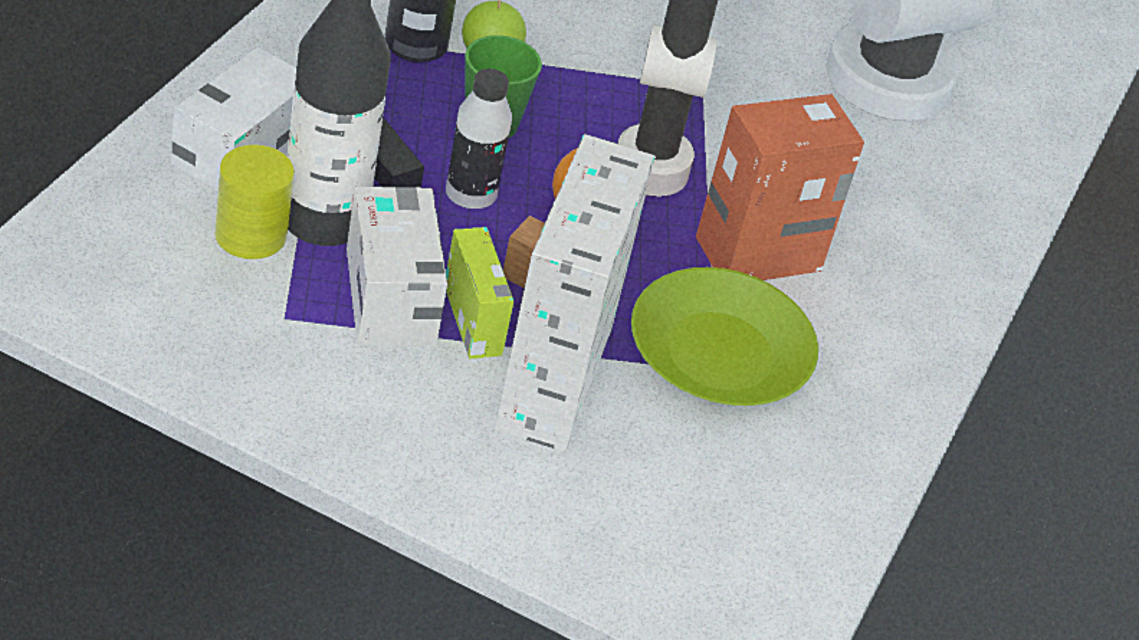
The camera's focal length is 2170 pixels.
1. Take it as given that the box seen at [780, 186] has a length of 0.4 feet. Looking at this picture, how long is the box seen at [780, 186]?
It's 0.4 feet, as stated.
